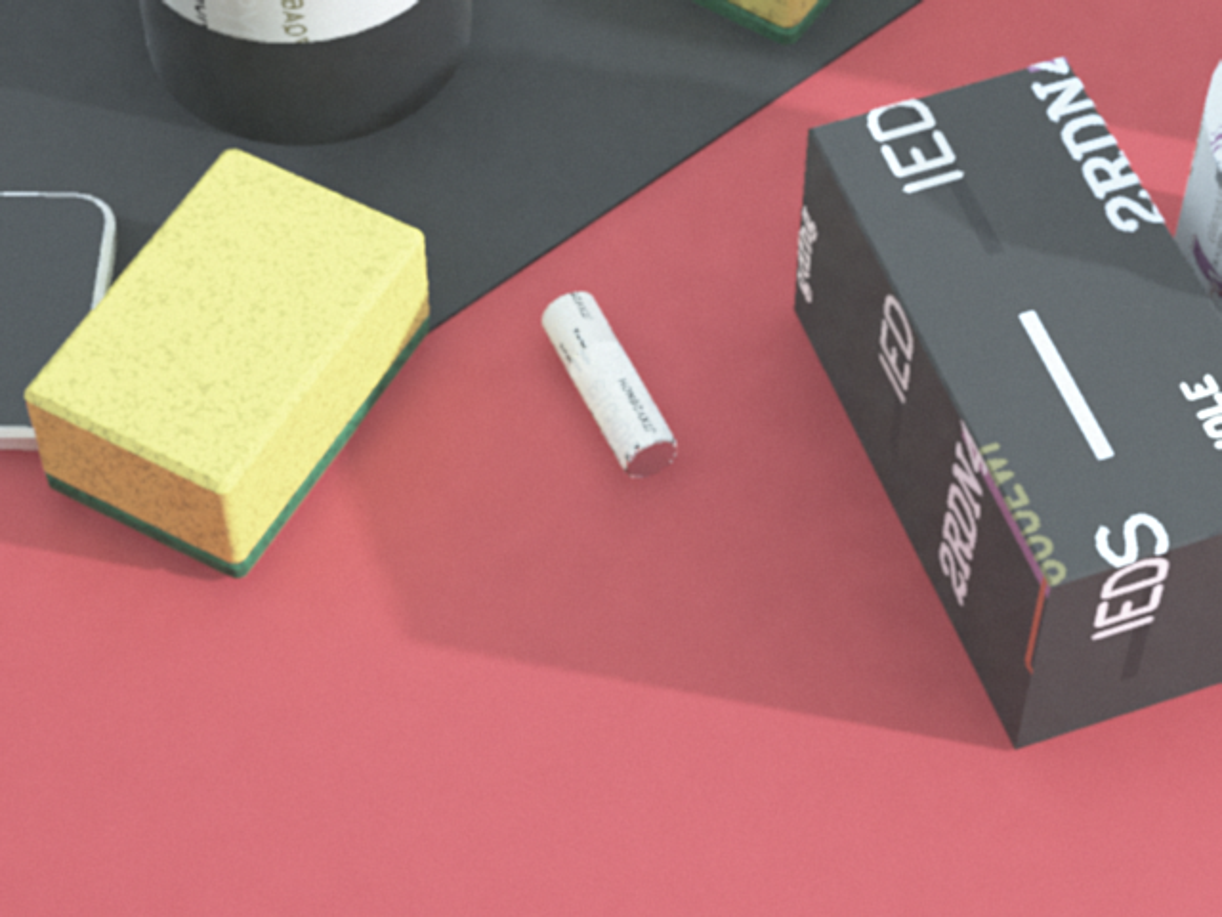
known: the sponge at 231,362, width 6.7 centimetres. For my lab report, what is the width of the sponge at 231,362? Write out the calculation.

True span = 6.7 cm (from the question)
Answer: 6.7 cm
